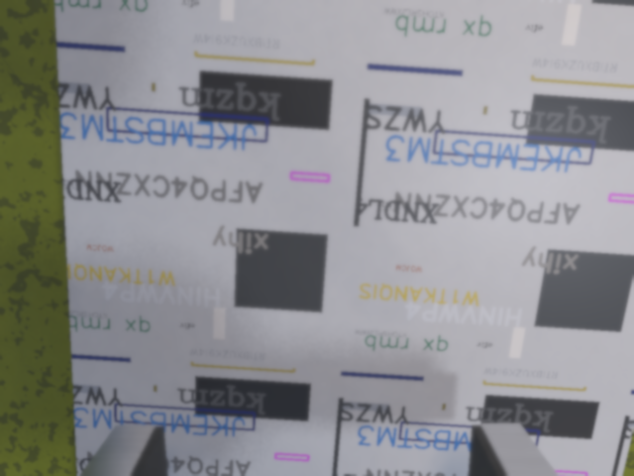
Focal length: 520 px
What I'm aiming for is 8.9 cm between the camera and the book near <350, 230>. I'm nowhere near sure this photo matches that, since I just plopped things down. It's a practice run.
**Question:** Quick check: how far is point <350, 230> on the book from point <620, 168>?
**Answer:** about 6.6 cm

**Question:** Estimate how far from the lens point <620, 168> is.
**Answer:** about 12.4 cm

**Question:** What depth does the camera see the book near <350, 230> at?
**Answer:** about 12.8 cm

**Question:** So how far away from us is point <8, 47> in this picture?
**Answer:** about 13.8 cm

